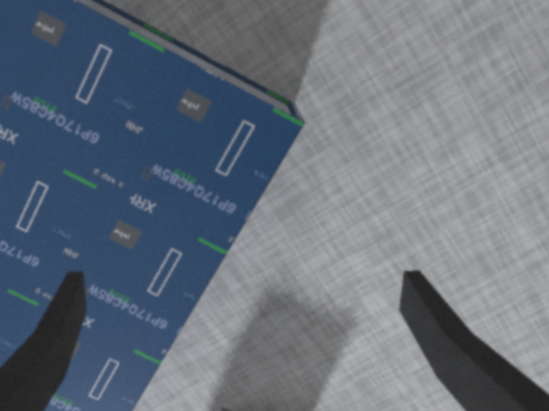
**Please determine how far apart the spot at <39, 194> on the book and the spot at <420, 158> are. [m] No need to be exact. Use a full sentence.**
In the real scene, the spot at <39, 194> on the book and the spot at <420, 158> are separated by 0.14 m, point to point.

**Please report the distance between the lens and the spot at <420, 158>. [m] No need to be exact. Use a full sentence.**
Along the camera's viewing axis, the spot at <420, 158> is 0.25 m out.

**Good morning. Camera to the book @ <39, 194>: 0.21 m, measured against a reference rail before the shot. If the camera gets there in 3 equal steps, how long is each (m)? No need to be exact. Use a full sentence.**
That would be 0.07 m.

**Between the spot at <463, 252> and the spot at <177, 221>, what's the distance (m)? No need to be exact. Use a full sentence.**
Going straight from the spot at <463, 252> to the spot at <177, 221> covers 0.12 m.

